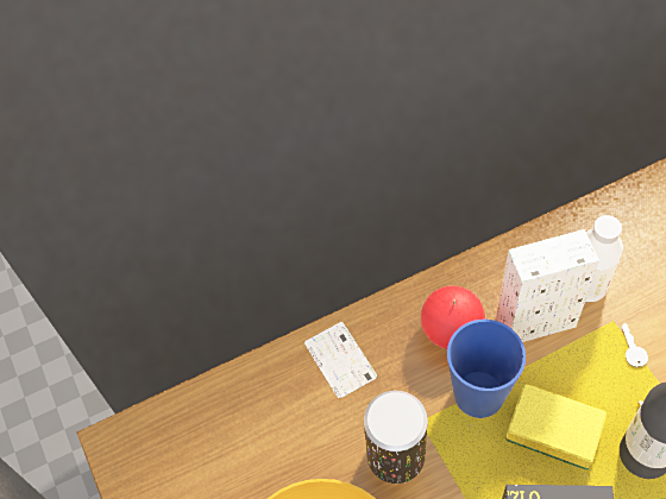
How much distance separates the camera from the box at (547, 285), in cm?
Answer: 106 cm.
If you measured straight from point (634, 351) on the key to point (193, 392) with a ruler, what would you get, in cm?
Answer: 53 cm.
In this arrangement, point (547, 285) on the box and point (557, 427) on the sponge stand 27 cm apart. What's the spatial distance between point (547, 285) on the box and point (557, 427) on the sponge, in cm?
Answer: 27 cm.
